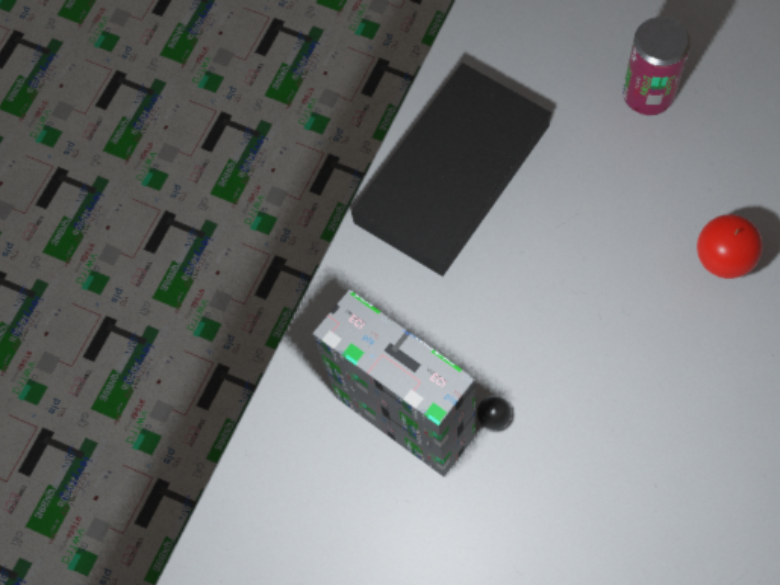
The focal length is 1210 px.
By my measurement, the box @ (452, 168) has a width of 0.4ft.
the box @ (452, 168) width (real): 0.4ft.
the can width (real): 0.2ft.
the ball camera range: 4ft.
